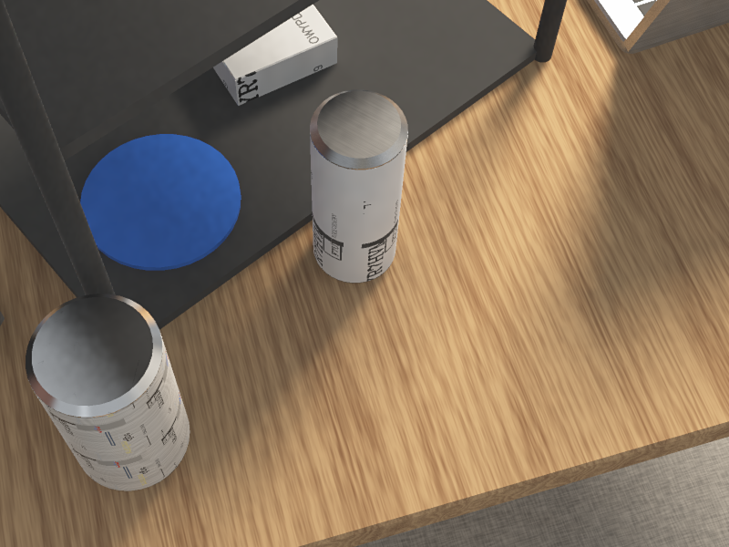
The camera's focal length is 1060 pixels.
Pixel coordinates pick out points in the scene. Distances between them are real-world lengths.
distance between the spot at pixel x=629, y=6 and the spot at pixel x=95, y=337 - 47.6cm
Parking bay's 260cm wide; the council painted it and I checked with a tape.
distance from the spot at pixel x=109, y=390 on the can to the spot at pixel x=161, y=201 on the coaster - 20.8cm
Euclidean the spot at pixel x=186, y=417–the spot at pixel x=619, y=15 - 43cm
